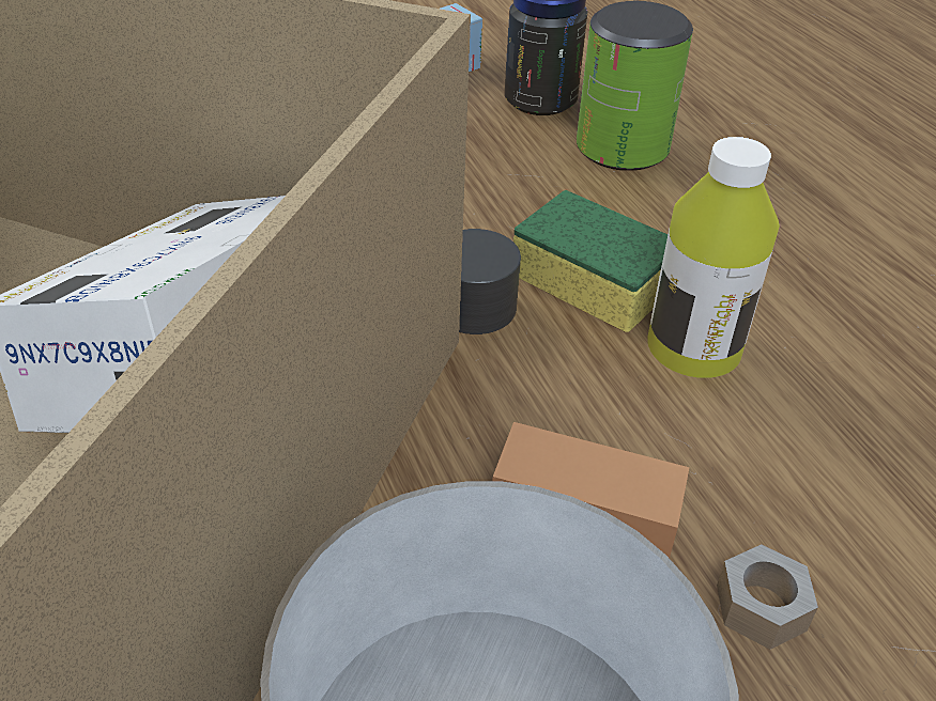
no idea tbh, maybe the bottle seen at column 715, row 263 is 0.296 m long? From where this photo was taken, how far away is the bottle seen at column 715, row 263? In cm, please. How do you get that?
True size ≈ 14.7 cm
Endpoints: (682, 374), (748, 139)
Apparent size = sqrt((748 - 682)^2 + (374 - 139)^2) = 244 px
Focal length ≈ 1000 px
Distance = focal length * true size / apparent size = 1000 * 14.7 / 244 = 60.2 cm
